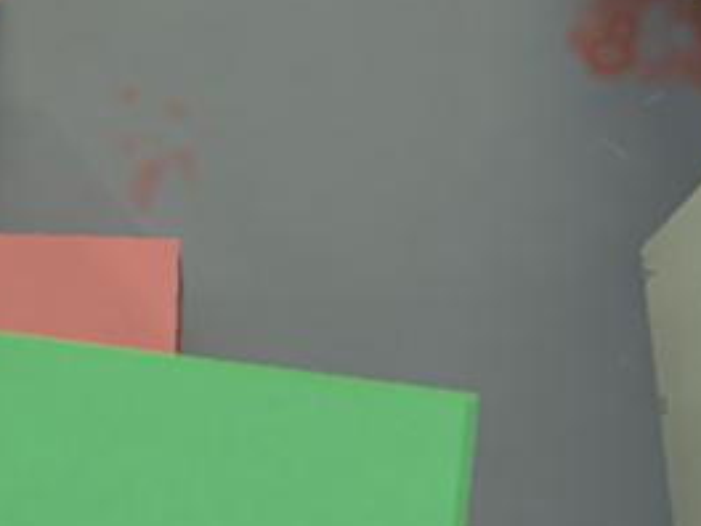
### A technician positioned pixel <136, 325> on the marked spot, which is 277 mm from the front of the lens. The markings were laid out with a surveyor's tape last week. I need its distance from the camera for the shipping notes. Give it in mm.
277

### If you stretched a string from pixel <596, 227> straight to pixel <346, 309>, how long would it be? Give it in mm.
40

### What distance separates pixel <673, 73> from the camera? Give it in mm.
321

